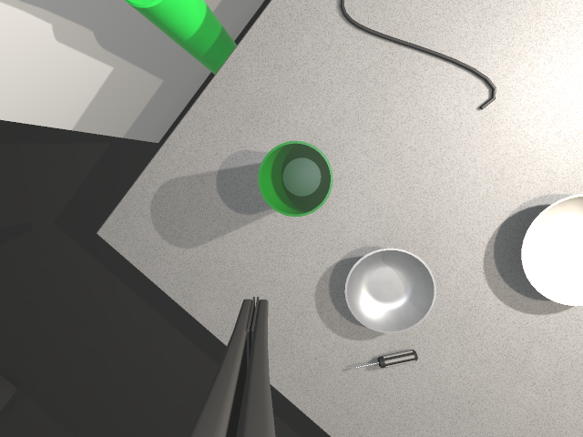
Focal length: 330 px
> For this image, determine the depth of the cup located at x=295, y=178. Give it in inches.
around 19.6 inches
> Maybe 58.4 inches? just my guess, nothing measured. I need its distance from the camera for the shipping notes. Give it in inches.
around 19.6 inches
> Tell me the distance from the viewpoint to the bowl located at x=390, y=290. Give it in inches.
around 20 inches
